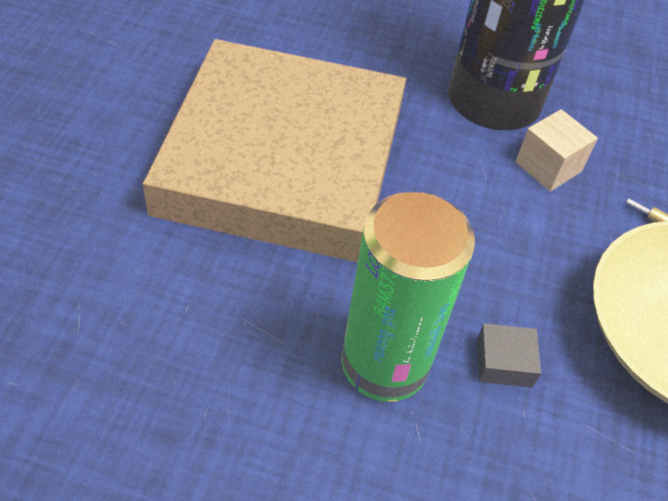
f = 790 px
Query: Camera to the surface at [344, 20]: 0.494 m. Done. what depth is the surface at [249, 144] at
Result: 0.39 m.
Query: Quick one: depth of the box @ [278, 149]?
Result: 0.39 m from the camera.
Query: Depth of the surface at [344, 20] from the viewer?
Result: Using the given value, 0.494 m.
